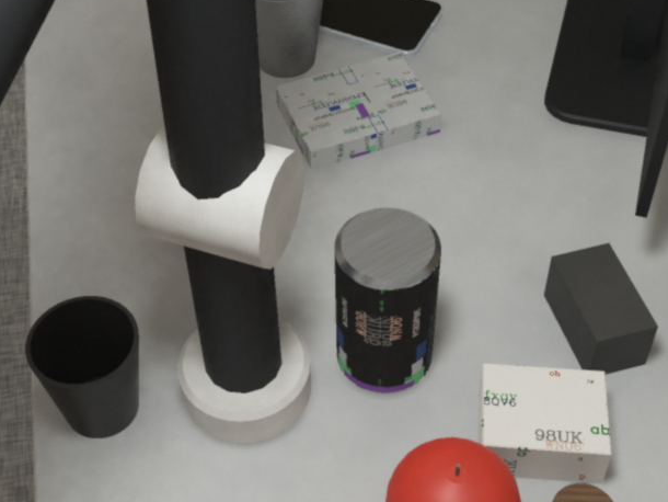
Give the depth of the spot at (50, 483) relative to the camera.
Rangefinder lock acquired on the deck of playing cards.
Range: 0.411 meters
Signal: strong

0.742 meters

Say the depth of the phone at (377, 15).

1.028 meters

